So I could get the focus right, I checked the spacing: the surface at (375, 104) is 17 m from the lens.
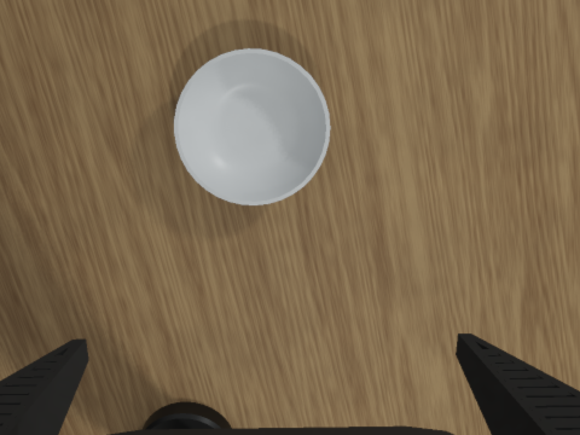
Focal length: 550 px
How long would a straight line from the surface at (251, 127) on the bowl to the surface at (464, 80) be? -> approximately 6.6 inches
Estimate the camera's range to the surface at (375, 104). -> 17 m can't be right. It looks like about 17 inches.
